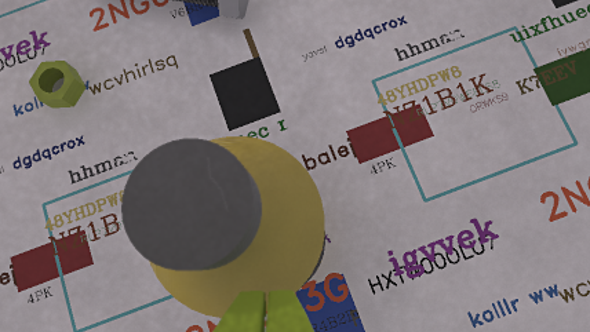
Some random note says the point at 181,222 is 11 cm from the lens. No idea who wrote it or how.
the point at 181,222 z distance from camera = 9.3 cm.
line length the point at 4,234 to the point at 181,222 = 22.9 cm.
